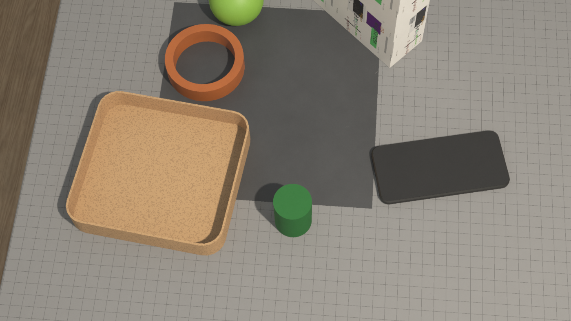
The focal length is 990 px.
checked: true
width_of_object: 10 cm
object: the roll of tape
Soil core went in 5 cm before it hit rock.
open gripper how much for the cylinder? 4 cm
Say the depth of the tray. 122 cm
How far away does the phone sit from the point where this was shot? 121 cm
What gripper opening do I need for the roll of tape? 10 cm
